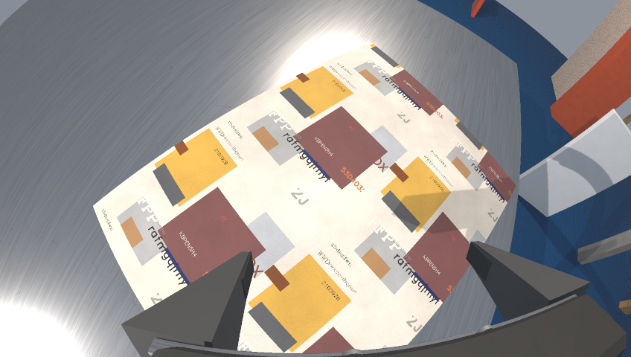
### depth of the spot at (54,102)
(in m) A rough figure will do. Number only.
0.18

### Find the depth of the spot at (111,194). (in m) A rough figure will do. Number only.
0.16

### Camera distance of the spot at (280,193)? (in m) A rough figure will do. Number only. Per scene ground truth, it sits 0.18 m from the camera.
0.18

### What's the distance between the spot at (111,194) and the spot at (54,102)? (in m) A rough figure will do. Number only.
0.15

